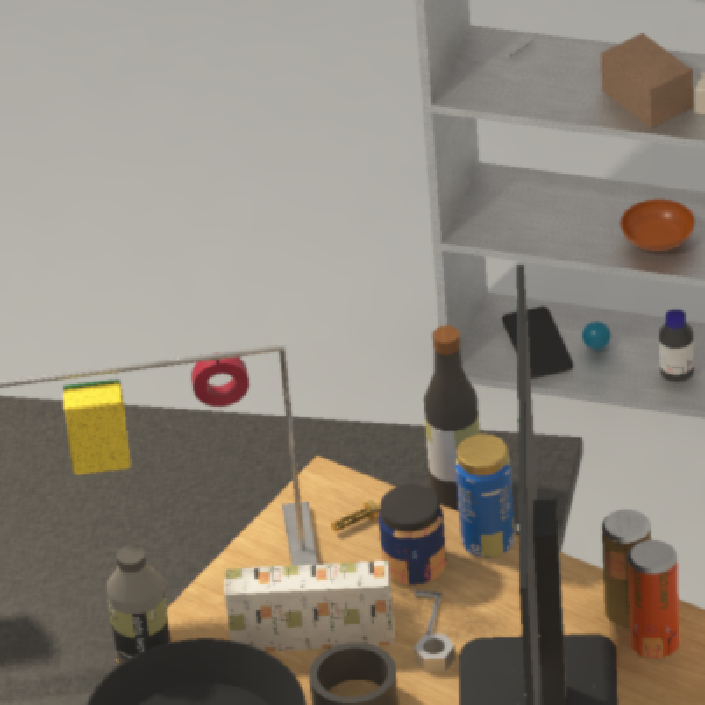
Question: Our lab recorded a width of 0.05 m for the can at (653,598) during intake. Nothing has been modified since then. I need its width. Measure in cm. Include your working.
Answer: Real span = 5.0 cm (your figure)
There's nothing to calculate: the width is 5.0 cm.
